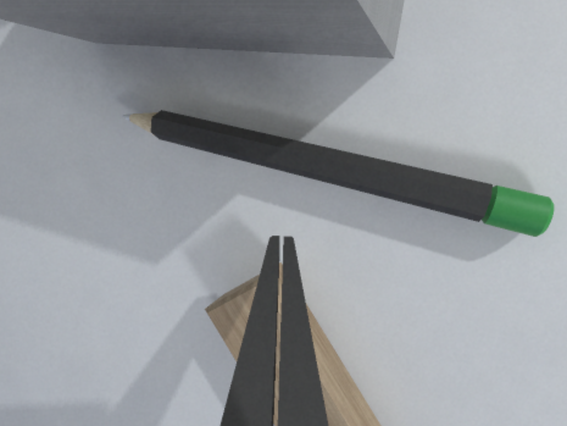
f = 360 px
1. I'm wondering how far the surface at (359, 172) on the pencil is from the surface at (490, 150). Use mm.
33 mm
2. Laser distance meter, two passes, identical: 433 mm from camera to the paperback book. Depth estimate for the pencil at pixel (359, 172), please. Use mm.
94 mm
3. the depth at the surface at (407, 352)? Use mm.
109 mm
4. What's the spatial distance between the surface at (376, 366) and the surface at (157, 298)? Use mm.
87 mm
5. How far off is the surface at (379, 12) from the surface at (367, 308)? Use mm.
80 mm
